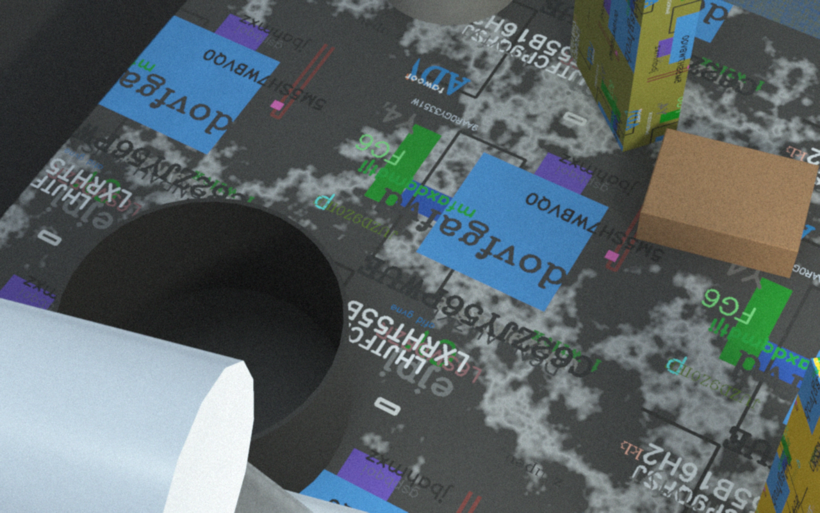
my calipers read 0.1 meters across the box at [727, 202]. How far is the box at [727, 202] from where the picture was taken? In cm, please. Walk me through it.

Physical size ≈ 10.0 cm (from the question)
Opposite edges: (649, 183), (804, 221)
Size in pixels = √((804 − 649)² + (221 − 183)²) = 160 px
Focal length ≈ 1700 px
Depth = focal length × physical size ÷ size in pixels = 1700 × 10.0 ÷ 160 = 106.2 cm
